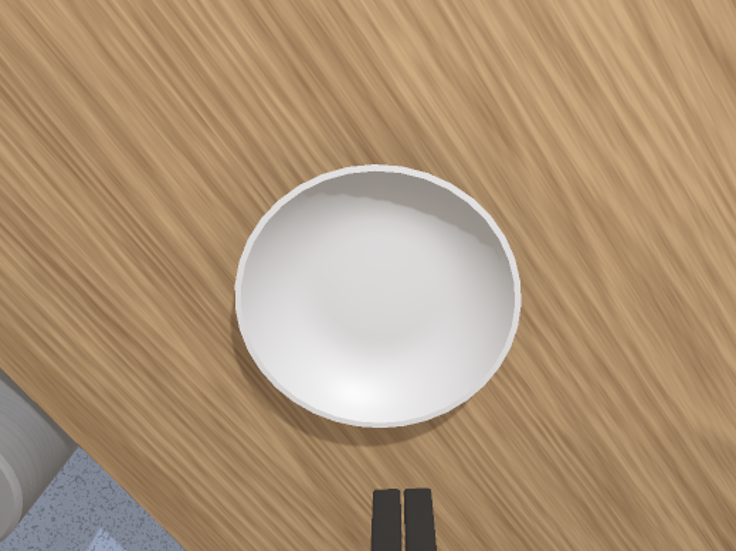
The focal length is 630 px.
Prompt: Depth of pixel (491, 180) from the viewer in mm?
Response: 303

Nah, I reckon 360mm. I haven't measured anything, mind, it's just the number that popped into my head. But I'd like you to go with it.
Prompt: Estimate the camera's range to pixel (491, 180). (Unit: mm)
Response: 303

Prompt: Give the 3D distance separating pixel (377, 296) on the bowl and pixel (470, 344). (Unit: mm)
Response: 53

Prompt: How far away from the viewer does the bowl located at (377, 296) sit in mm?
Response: 323

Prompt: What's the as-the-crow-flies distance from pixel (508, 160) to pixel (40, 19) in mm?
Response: 225

